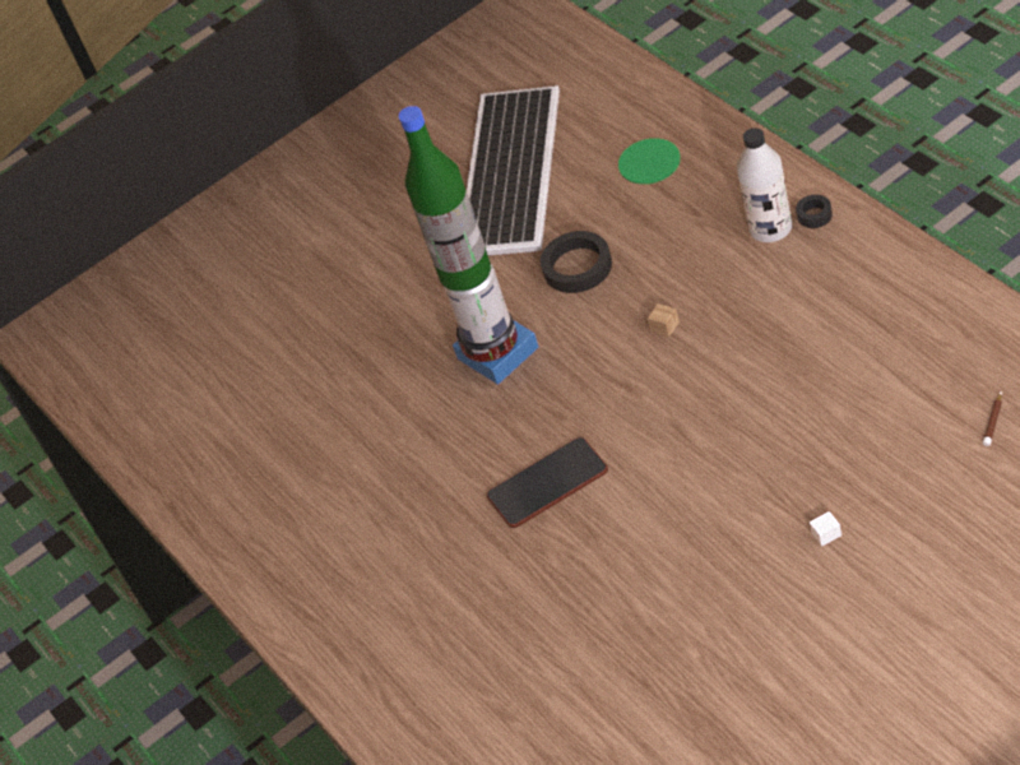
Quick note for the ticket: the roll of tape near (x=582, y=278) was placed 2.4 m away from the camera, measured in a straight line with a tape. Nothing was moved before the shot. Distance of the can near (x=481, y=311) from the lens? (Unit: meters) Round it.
2.3
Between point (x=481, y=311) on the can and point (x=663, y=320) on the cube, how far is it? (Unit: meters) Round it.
0.2
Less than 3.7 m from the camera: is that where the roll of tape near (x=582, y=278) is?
yes
